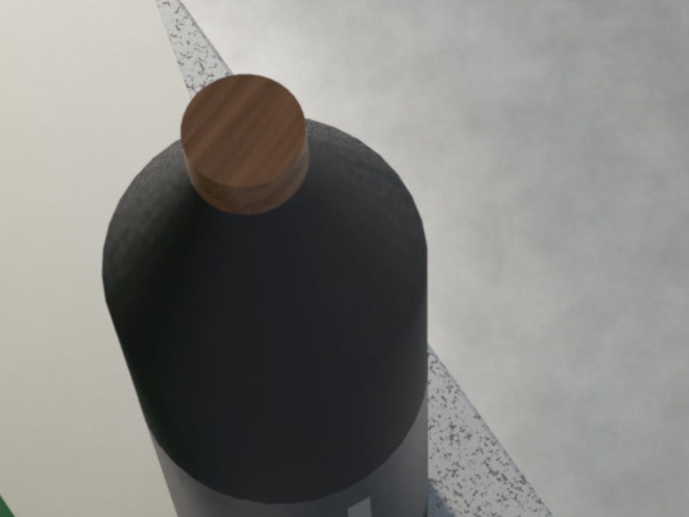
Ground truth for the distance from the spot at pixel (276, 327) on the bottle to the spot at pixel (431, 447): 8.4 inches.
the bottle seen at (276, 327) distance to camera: 18.4 inches
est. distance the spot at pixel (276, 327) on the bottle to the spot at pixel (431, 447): 8.4 inches
